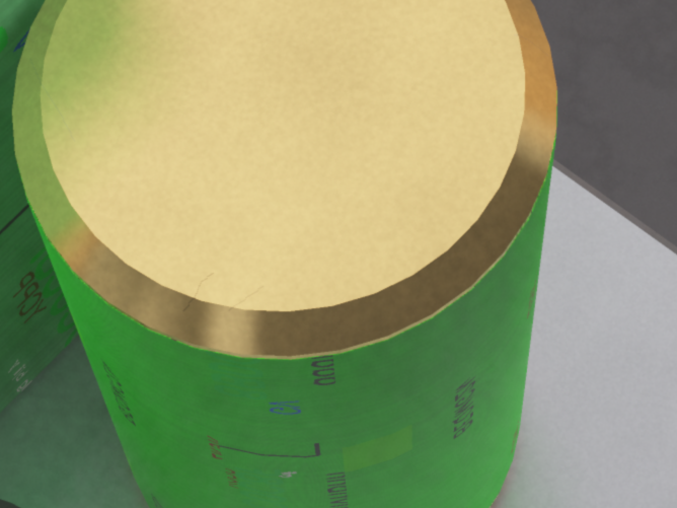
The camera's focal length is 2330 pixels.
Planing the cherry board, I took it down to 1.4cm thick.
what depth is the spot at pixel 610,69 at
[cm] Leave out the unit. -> 113
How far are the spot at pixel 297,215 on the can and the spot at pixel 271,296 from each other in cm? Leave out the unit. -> 1.1
